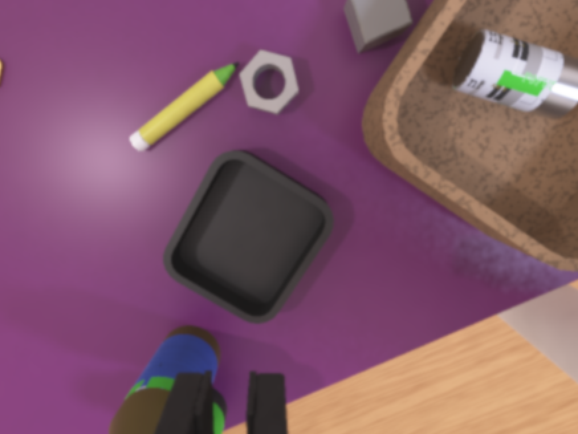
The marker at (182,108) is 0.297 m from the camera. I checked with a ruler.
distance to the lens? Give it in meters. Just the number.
0.297

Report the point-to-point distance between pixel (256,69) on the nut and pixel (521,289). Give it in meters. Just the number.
0.275

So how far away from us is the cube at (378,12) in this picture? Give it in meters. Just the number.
0.269

